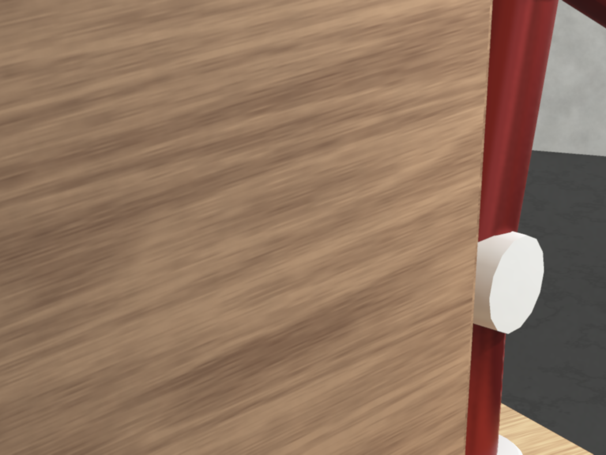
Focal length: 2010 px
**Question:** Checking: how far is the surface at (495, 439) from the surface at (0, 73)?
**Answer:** 67.4 cm

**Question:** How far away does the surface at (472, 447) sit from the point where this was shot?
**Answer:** 150.5 cm

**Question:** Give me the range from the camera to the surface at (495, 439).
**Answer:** 151.8 cm

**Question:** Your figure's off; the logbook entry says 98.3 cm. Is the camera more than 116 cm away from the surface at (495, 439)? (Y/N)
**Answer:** N

